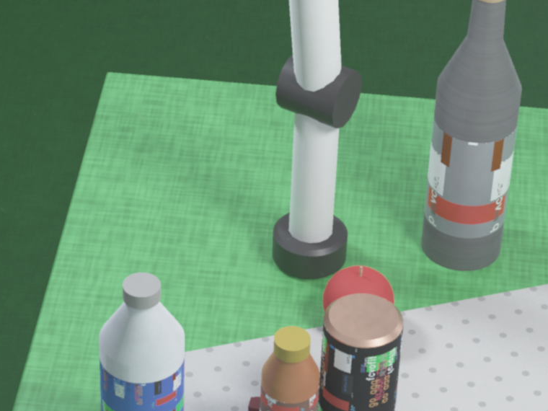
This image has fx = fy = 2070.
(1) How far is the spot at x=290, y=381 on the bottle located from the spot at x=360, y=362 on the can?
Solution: 0.2 feet.
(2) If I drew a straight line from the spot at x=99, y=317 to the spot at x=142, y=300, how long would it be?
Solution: 0.9 feet.
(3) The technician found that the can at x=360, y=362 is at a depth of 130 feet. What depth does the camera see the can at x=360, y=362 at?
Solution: 130 feet can't be right. It looks like about 5.6 feet.
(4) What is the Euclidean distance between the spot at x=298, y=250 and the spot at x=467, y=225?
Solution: 0.5 feet.
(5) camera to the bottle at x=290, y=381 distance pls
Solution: 5.5 feet.
